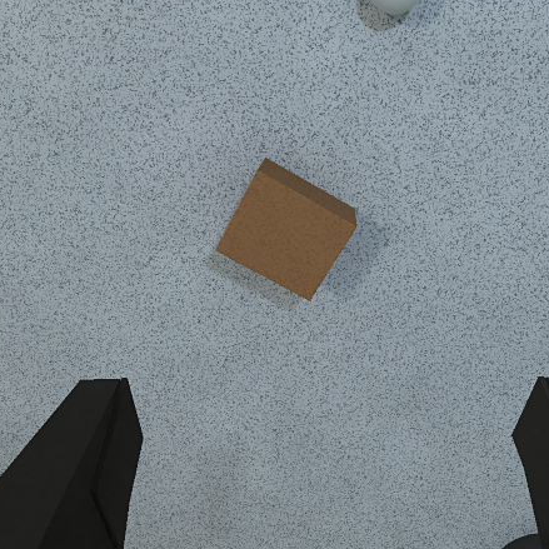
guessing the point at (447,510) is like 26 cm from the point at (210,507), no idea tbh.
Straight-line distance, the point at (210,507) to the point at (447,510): 21.9 cm.
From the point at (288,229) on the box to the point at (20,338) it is 25.7 cm.
